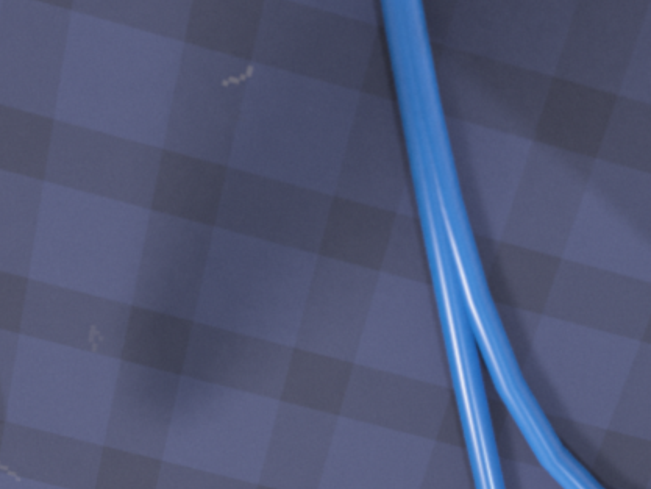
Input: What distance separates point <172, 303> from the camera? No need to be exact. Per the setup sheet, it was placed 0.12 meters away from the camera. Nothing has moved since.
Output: 0.12 meters
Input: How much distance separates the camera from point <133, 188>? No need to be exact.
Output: 0.12 meters
